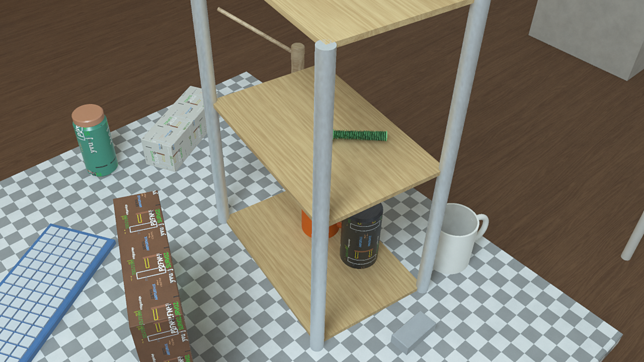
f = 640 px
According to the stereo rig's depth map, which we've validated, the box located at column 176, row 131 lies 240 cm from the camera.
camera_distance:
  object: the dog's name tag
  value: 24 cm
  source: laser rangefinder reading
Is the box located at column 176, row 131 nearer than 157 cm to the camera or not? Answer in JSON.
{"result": false}
